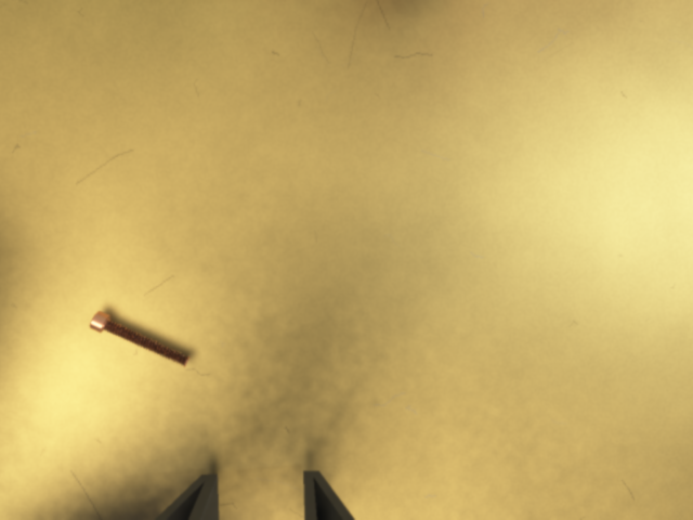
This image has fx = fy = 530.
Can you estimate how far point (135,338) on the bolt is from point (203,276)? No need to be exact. Looks like 0.02 meters.
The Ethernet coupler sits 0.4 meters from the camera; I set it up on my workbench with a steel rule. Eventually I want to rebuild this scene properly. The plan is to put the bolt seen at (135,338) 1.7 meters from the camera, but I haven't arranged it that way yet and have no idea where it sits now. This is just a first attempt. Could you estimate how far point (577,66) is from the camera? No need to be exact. It's roughly 0.14 meters from the lens.
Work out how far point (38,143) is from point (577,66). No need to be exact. 0.13 meters
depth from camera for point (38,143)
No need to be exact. It's about 0.12 meters away.
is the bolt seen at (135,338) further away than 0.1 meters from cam yes
